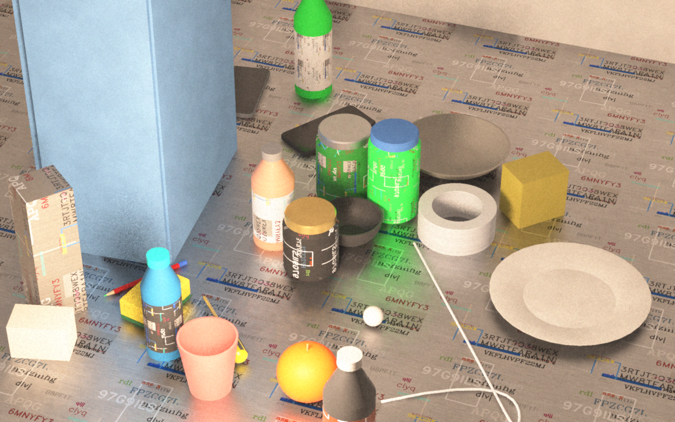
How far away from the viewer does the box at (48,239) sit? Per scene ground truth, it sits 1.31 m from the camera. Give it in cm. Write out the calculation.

Depth = 131.0 cm (from the question)
So the depth is 131.0 cm.
